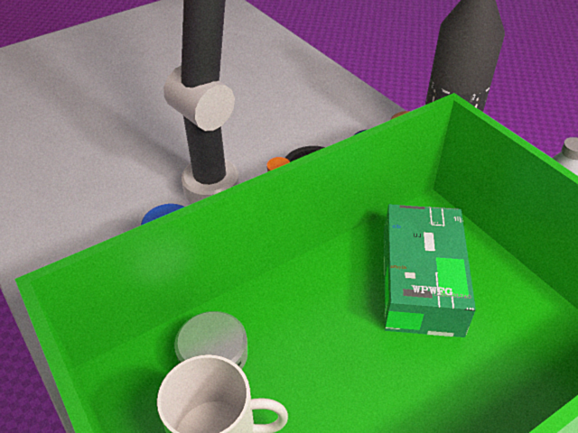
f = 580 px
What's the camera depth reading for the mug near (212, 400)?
26 in.
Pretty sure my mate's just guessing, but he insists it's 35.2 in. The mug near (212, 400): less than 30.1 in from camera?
Yes.
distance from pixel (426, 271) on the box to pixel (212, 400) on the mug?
11.8 in.
